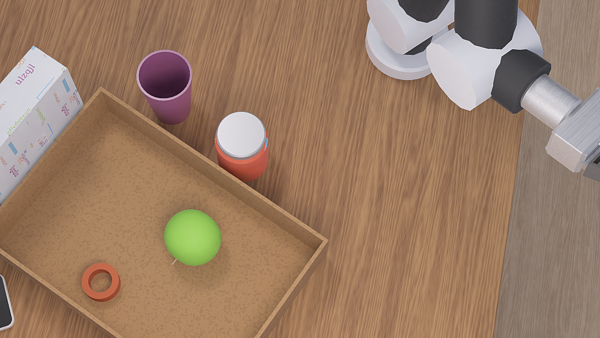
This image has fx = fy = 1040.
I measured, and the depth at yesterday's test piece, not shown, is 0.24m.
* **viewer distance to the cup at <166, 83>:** 1.48m
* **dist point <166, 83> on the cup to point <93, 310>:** 0.33m
